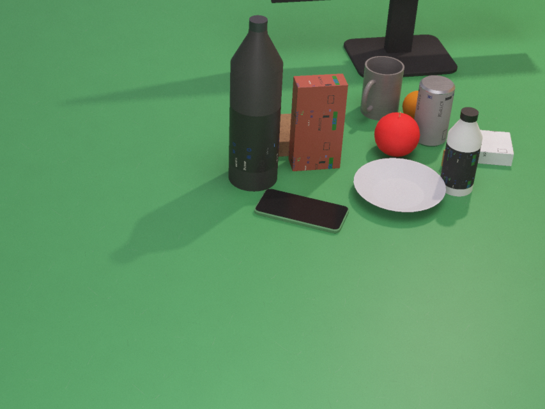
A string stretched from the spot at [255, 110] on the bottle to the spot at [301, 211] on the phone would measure 19 centimetres.
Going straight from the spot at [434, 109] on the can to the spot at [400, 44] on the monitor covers 36 centimetres.
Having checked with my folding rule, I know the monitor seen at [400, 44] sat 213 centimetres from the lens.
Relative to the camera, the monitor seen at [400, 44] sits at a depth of 213 centimetres.
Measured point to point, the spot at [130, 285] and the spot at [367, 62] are 70 centimetres apart.
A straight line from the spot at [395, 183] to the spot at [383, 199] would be 5 centimetres long.
